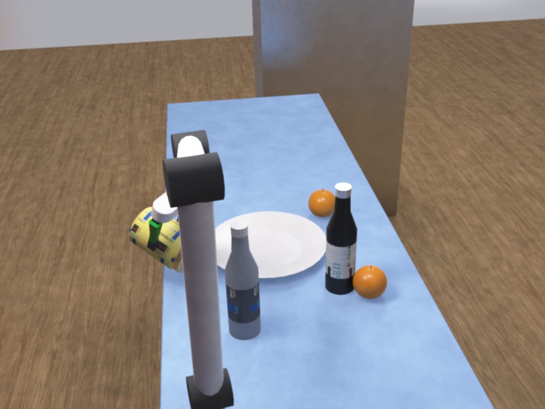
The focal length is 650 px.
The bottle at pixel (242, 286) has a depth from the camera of 1.13 metres.
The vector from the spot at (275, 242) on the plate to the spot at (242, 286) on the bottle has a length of 0.34 metres.
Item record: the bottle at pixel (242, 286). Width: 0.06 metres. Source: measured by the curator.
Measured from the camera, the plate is 1.52 metres away.
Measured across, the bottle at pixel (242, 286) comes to 0.06 metres.
